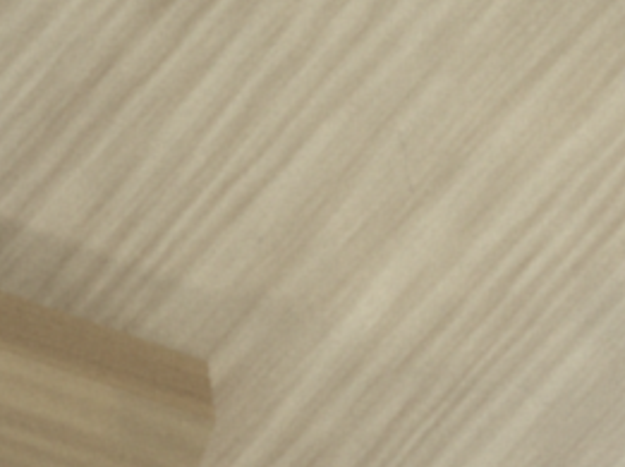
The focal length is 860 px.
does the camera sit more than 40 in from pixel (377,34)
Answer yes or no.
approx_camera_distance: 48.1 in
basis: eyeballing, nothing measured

No.

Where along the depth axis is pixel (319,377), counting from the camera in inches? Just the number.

8.5

